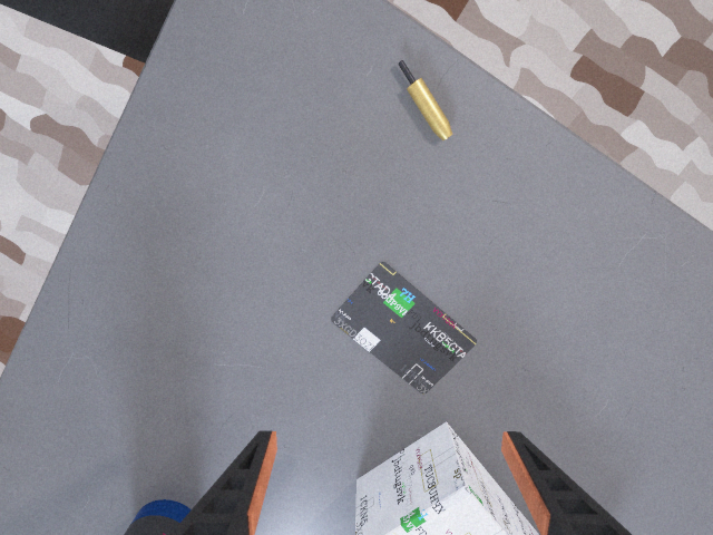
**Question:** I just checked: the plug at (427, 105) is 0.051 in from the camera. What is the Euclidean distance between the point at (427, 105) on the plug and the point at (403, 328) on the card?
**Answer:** 5.5 in.

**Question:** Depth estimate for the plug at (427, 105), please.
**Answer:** It looks closer to 9.7 in, so I'd double-check that 0.051 in.

